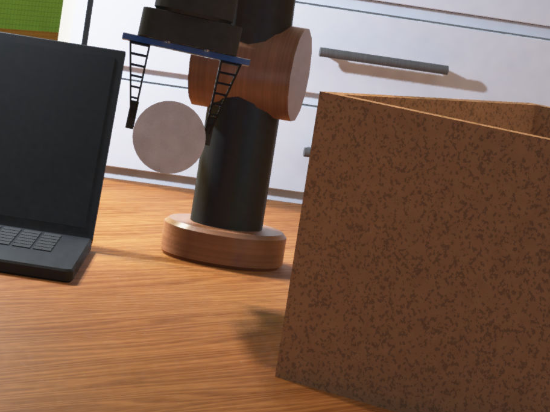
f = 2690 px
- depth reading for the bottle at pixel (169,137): 2.2 meters.
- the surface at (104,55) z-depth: 2.6 meters.
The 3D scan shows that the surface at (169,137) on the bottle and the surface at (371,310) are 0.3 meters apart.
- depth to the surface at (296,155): 3.16 meters.
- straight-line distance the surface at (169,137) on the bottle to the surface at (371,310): 0.3 meters.
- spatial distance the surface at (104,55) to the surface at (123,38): 0.3 meters.
